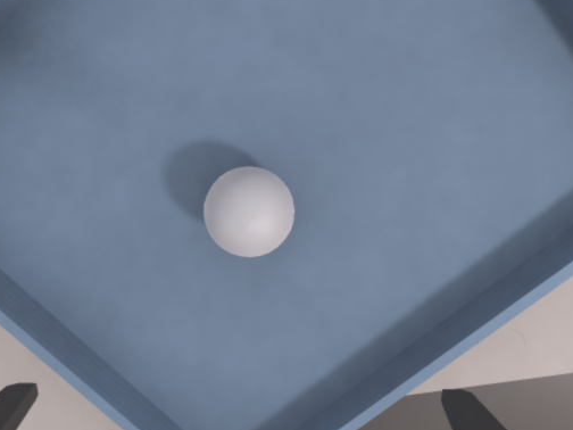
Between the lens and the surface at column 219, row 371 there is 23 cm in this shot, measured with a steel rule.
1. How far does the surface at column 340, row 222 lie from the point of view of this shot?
21 cm.
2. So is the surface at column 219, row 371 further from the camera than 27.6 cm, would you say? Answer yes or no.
No.
